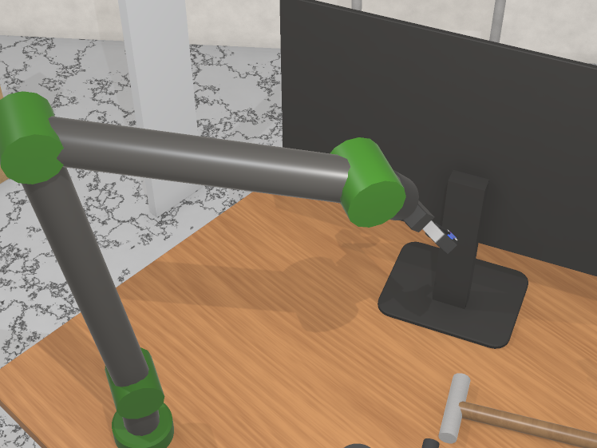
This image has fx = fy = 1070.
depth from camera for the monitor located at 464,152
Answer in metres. Around 1.547 m
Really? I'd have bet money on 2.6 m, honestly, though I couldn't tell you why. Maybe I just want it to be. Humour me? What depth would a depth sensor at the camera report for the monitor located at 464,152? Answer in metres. Around 1.547 m
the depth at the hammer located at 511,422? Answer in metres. Around 1.578 m
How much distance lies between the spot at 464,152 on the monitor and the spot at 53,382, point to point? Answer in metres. Around 0.718 m
